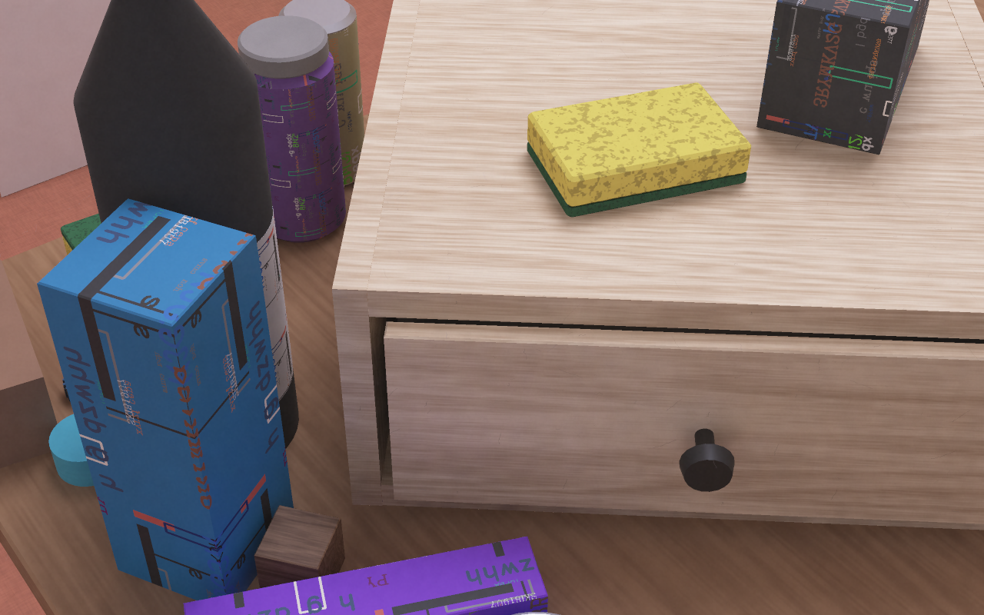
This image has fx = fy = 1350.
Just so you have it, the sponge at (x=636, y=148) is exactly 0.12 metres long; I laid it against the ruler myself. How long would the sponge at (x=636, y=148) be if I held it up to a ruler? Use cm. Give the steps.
Actual span: about 12.0 cm (from the question)
No estimate is needed, so the answer is 12.0 cm.
